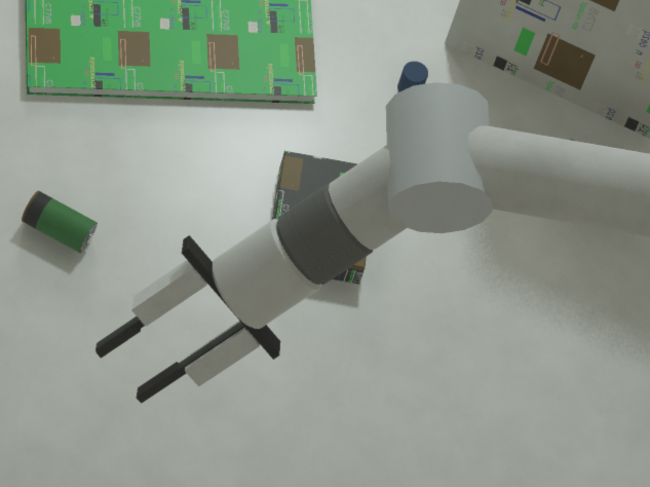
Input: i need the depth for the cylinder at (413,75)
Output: Looks like 2.4m.
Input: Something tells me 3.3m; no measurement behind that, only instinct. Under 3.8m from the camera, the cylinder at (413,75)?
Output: Yes.
